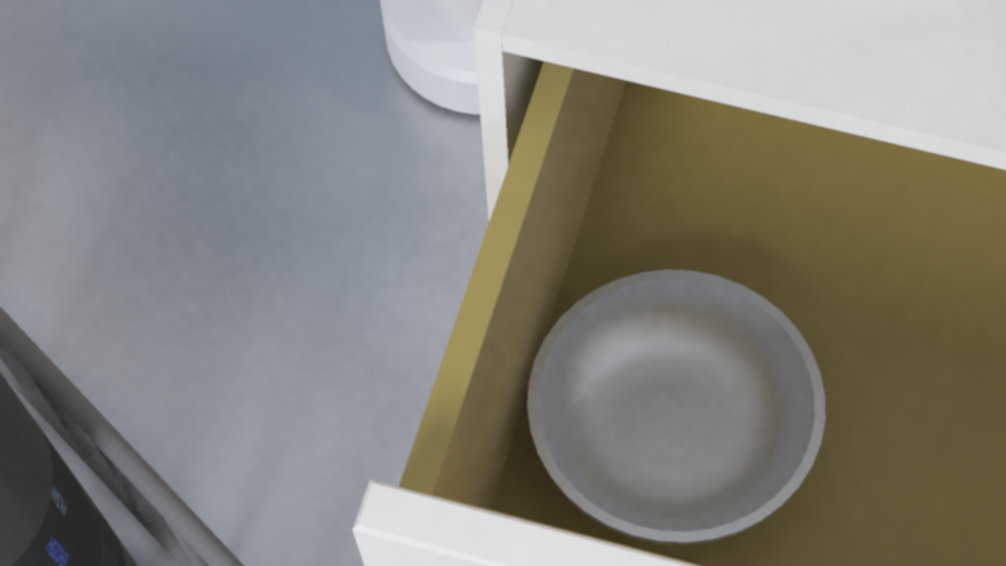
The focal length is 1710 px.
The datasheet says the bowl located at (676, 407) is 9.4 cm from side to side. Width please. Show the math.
Actual span ≈ 9.4 cm, as given
Answer: 9.4 cm
